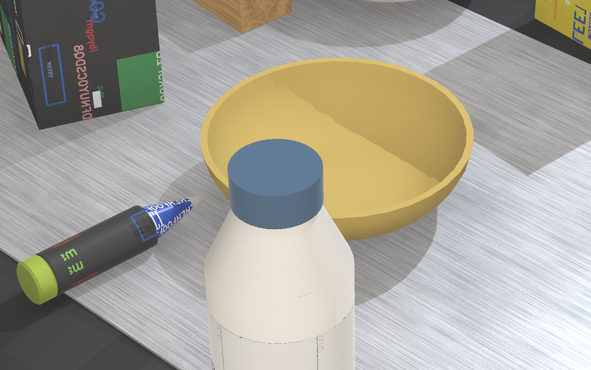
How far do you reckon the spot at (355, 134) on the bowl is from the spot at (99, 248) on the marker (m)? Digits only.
0.137
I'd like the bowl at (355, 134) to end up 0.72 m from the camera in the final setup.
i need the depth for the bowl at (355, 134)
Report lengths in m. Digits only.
0.752
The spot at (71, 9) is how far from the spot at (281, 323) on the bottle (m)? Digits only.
0.254
